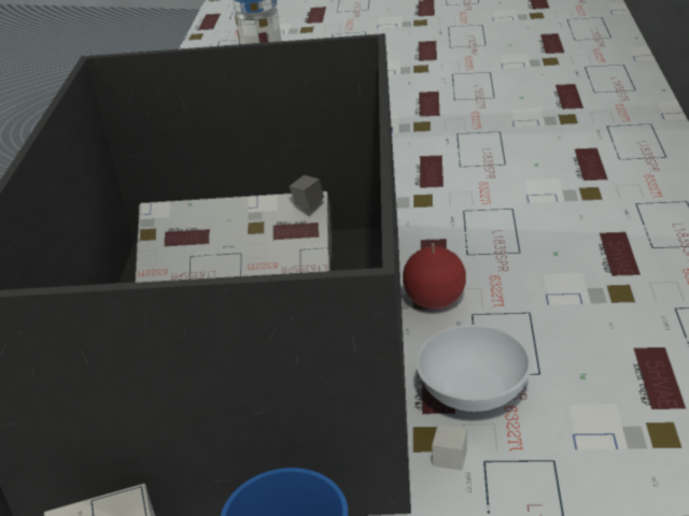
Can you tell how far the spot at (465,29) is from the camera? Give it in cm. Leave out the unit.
148.1
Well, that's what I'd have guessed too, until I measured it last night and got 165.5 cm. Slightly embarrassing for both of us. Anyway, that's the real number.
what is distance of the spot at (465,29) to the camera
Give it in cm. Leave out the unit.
165.5
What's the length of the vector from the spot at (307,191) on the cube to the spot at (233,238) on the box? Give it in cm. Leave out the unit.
9.8
